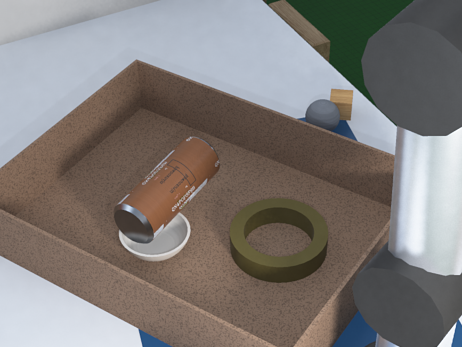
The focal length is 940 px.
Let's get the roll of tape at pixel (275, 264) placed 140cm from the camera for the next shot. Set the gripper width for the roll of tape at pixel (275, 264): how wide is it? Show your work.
Depth: about 100.9 cm
Endpoints: (230, 240), (327, 240)
Apparent size = 327 - 230 = 97 px
Physical size = depth * apparent size / focal length = 100.9 * 97 / 940 = 10.4 cm
